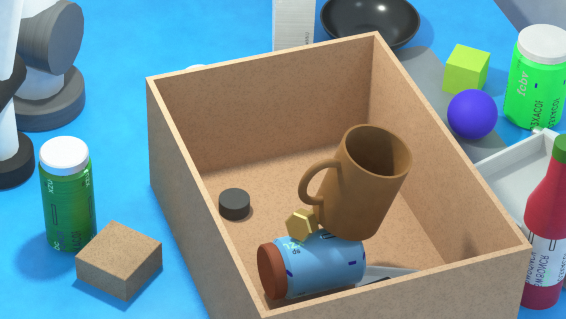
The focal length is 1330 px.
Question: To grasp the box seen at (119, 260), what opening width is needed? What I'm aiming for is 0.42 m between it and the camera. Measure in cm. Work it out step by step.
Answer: Depth ≈ 155.6 cm
Edge pixels: (87, 244), (151, 275)
Size in pixels = sqrt((151 - 87)^2 + (275 - 244)^2) = 71 px
Real size = depth * size in pixels / focal length = 155.6 * 71 / 1330 = 8.3 cm
